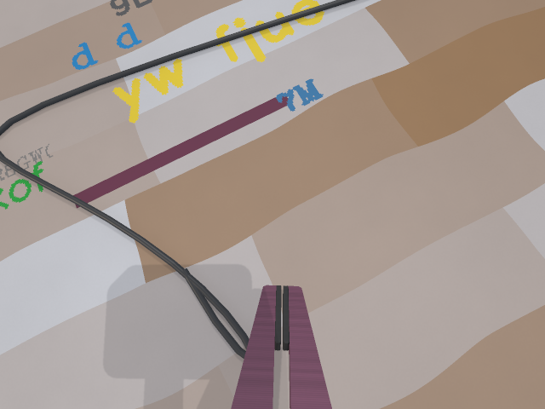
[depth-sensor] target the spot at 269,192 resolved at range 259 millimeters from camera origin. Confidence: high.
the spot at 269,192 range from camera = 259 millimeters
